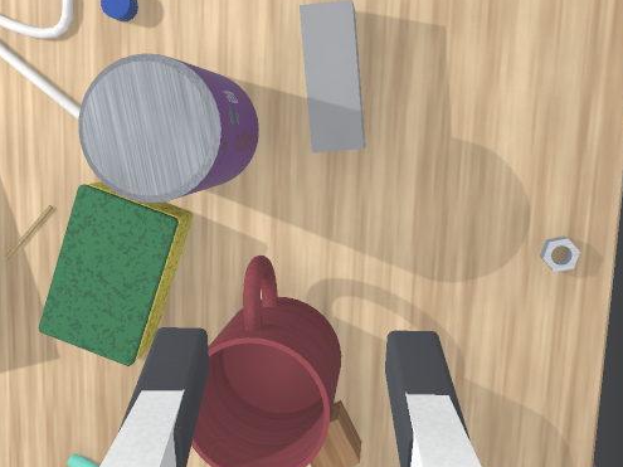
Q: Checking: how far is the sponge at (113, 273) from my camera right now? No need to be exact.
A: 0.42 m
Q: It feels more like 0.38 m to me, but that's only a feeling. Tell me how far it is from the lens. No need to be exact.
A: 0.42 m
